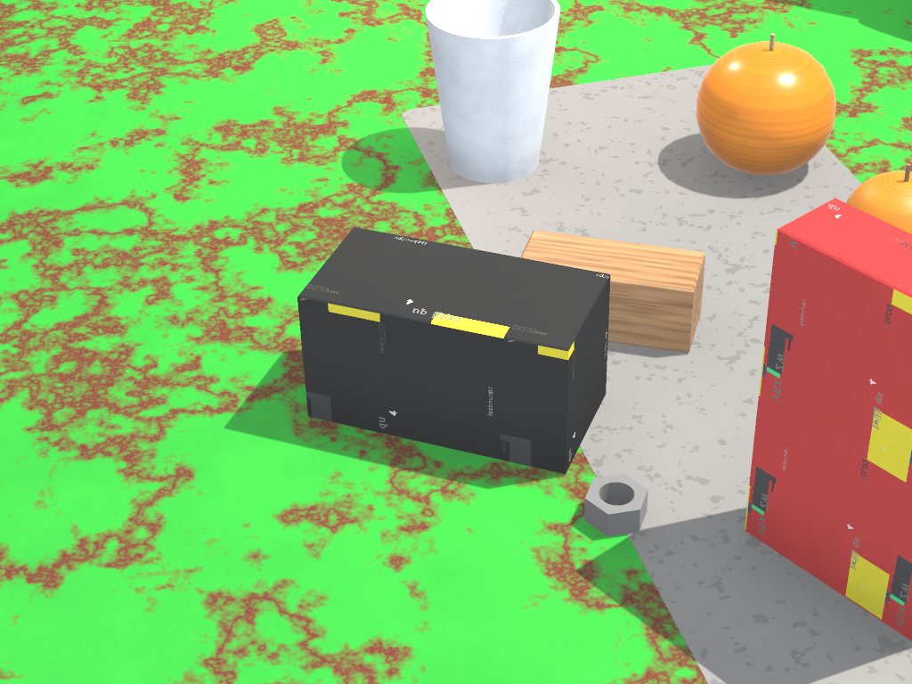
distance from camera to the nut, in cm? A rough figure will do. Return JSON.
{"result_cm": 77}
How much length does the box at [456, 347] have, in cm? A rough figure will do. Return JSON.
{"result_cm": 15}
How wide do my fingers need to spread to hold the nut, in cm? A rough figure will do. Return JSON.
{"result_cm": 3}
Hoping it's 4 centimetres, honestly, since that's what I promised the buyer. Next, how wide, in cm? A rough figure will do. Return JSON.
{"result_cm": 3}
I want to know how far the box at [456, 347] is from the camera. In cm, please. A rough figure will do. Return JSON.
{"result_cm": 77}
